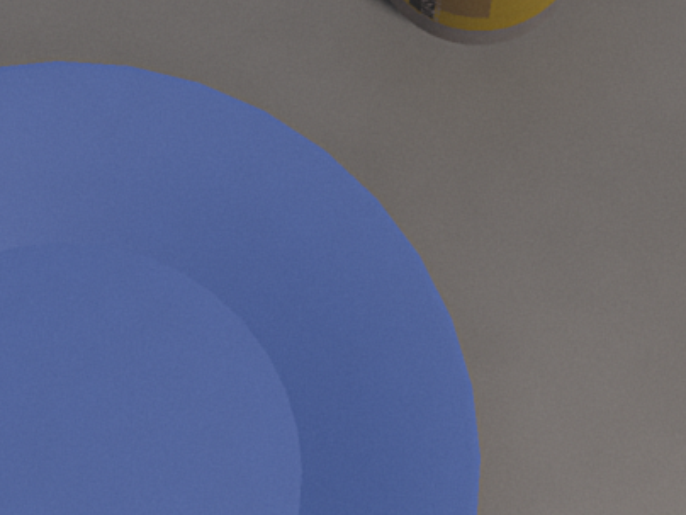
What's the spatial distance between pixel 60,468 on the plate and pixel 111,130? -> 0.1 m
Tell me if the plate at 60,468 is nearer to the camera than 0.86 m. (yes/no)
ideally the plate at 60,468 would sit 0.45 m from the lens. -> no
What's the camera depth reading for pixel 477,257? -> 1.54 m
